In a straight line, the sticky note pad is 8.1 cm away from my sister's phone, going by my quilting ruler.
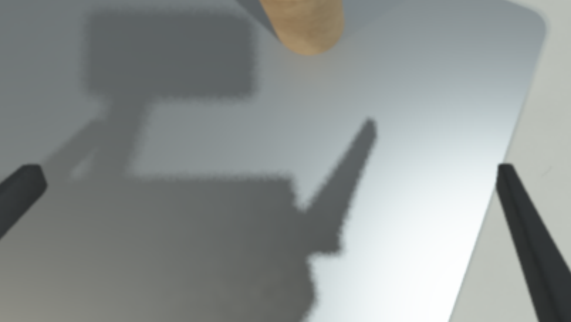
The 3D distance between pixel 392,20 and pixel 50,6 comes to 14.9 cm.
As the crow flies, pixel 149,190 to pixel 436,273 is 12 cm.
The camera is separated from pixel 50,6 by 23.7 cm.
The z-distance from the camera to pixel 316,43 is 20.2 cm.
